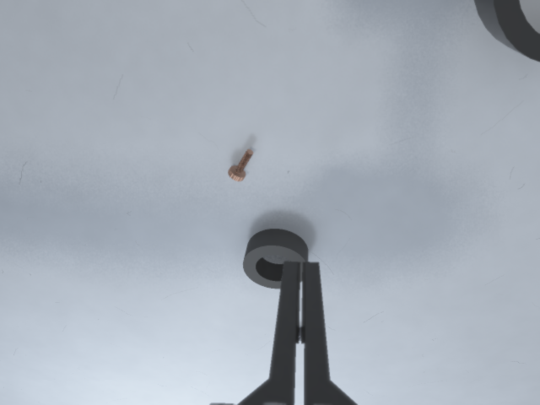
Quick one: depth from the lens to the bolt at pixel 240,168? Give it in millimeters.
Roughly 221 mm
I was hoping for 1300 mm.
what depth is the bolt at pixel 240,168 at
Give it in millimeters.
Roughly 221 mm
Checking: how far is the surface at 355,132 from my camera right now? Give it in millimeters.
Roughly 202 mm
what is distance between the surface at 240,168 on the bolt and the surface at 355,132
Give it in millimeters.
Roughly 80 mm
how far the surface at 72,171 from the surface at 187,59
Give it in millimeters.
Roughly 130 mm
